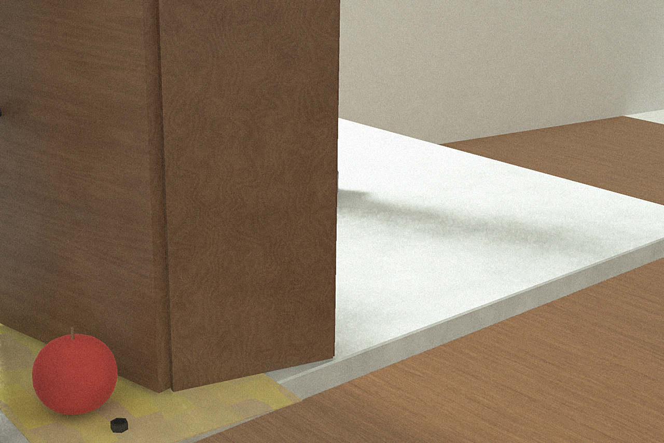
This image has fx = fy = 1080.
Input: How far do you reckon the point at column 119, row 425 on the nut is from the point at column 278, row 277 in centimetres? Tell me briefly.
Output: Estimated: 19.1 centimeters.
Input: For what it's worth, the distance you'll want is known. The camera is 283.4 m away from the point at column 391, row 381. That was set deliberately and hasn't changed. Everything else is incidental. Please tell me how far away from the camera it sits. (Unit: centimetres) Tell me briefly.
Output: That 283.4 m doesn't fit this picture. I'd estimate 283.4 centimeters.
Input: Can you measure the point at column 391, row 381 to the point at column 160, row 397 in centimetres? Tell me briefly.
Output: My estimate is 193.4 centimeters.
